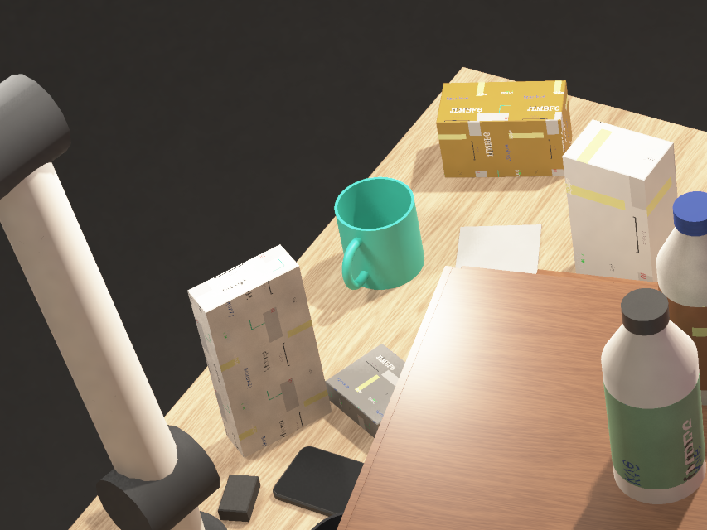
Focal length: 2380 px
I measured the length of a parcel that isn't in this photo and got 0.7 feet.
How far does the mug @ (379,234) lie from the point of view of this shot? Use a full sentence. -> The z-distance from the camera to the mug @ (379,234) is 8 feet.
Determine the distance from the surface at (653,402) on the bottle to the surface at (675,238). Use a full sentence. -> Taking depth into account, the surface at (653,402) on the bottle and the surface at (675,238) are 0.4 feet apart.
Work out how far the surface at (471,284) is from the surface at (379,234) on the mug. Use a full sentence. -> Between the surface at (379,234) on the mug and the surface at (471,284), the distance is 2.2 feet.
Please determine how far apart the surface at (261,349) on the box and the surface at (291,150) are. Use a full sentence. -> The direct distance between the surface at (261,349) on the box and the surface at (291,150) works out to 5.9 feet.
